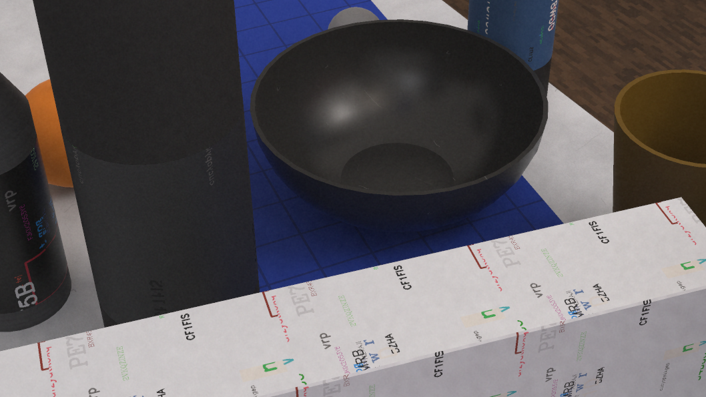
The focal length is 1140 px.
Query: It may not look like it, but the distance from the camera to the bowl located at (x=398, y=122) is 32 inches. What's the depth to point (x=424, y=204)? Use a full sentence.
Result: In camera coordinates, point (x=424, y=204) has a depth of 26.2 inches.
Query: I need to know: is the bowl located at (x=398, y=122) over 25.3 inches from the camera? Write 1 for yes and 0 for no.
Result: 1
